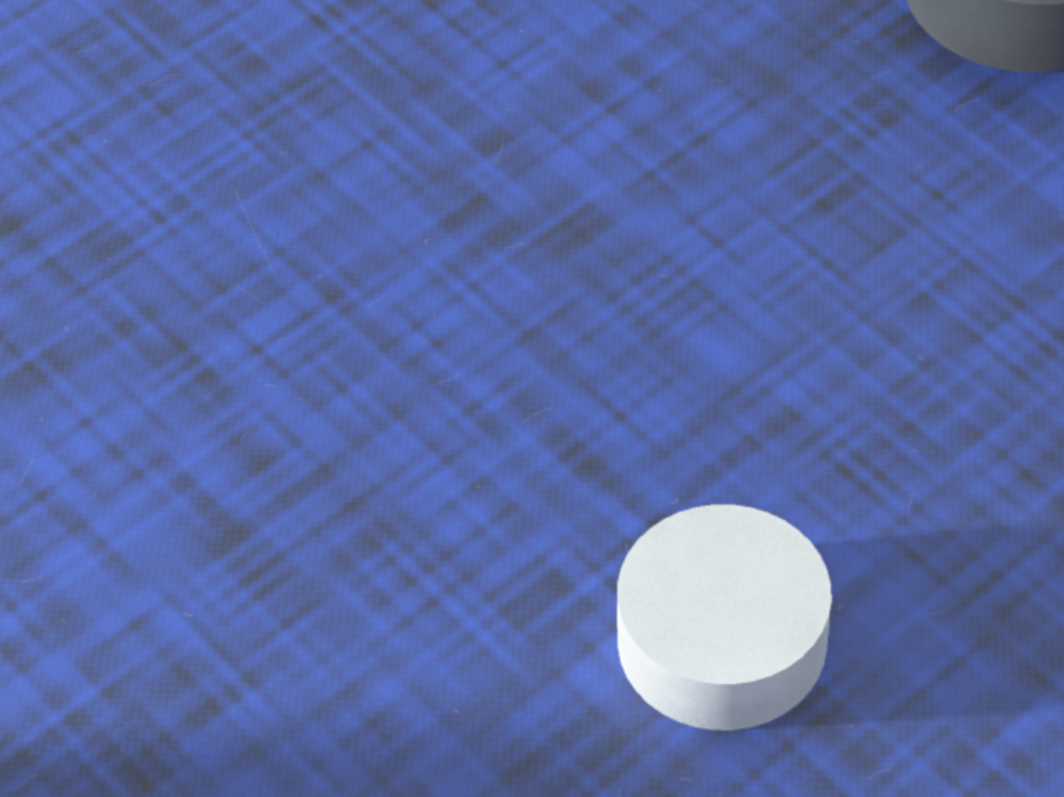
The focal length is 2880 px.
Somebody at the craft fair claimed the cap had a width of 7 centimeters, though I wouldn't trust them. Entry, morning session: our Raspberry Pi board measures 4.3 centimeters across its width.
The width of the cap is 5.1 centimeters.
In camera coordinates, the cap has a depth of 70.1 centimeters.
